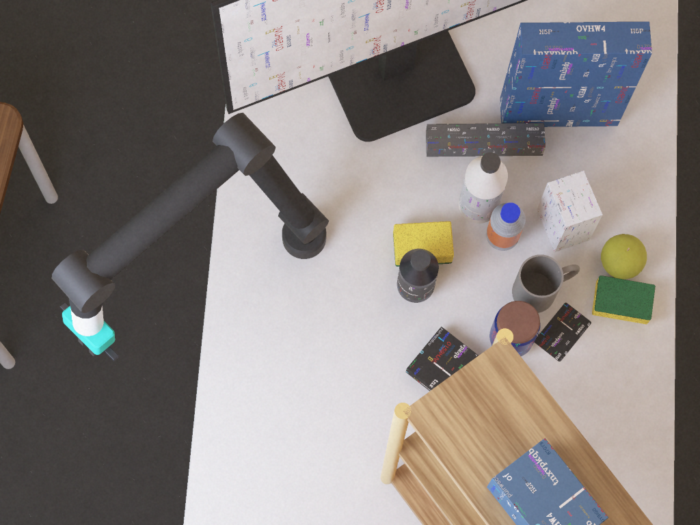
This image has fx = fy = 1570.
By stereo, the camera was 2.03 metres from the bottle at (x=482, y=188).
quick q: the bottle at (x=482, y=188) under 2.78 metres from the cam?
yes
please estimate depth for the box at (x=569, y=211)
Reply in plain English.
The range from the camera to the box at (x=569, y=211) is 2.04 metres.
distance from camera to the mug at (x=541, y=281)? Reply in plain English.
The z-distance from the camera to the mug at (x=541, y=281) is 2.12 metres.
